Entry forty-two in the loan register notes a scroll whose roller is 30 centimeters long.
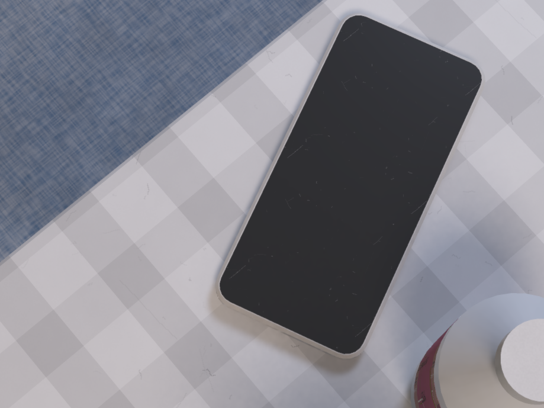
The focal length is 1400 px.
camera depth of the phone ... 66.1 centimeters
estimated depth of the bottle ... 50.4 centimeters
